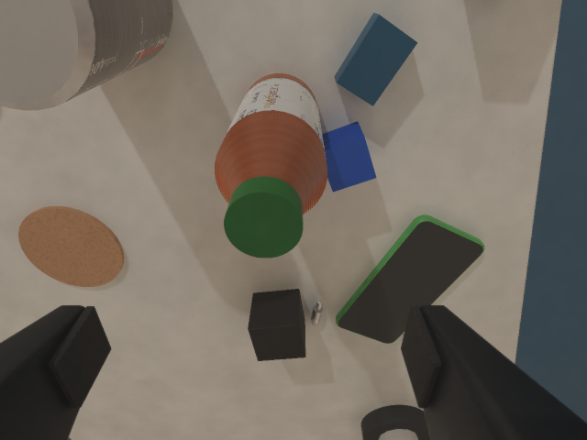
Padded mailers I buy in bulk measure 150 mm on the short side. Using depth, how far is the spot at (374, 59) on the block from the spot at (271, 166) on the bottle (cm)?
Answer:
It comes to 12.3 cm.
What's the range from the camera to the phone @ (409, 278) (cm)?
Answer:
33.1 cm or so.
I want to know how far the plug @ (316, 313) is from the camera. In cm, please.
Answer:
The depth is 35.5 cm.
